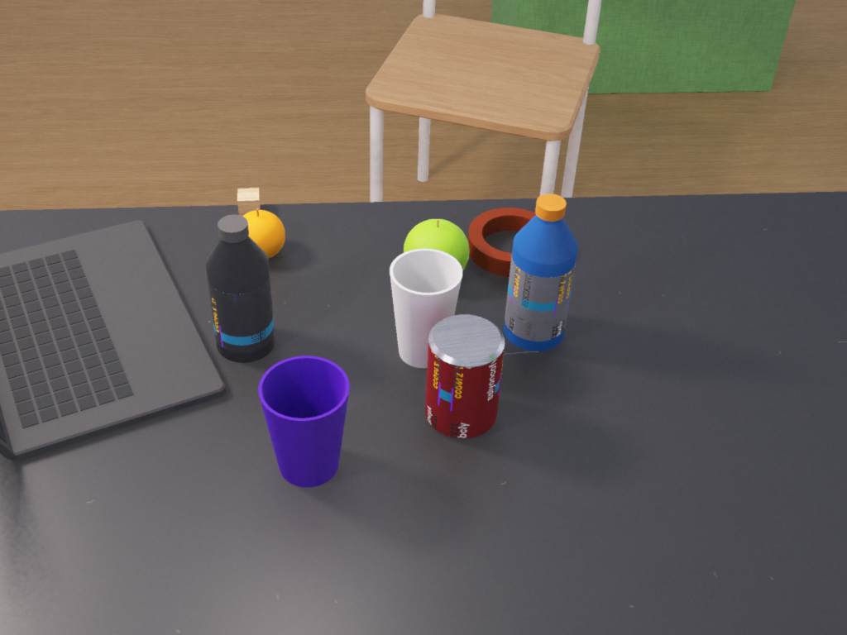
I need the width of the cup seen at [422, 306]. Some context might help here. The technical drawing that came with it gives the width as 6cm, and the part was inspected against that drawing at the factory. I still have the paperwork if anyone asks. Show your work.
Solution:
Physical size = 6.0 cm (given)
There's nothing to calculate: the width is 6.0 cm.
